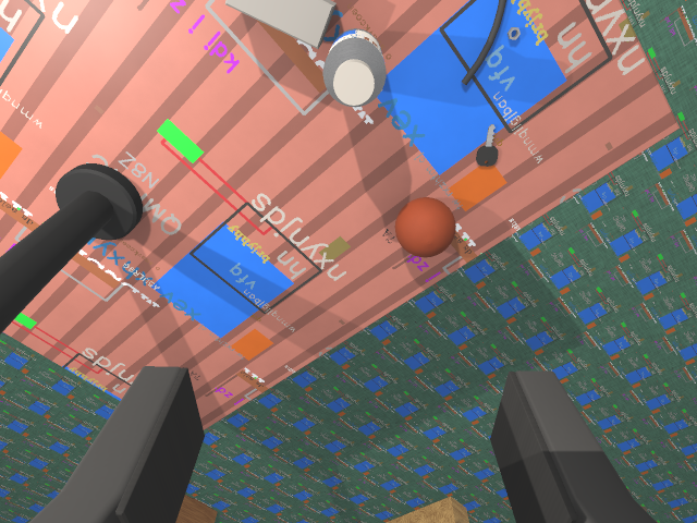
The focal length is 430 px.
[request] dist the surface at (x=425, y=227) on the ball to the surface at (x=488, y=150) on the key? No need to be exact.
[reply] About 11 centimeters.
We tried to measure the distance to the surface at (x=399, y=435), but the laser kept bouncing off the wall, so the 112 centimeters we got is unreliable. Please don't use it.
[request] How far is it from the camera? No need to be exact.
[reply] About 178 centimeters.
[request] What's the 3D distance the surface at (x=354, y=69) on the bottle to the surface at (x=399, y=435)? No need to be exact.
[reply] About 171 centimeters.
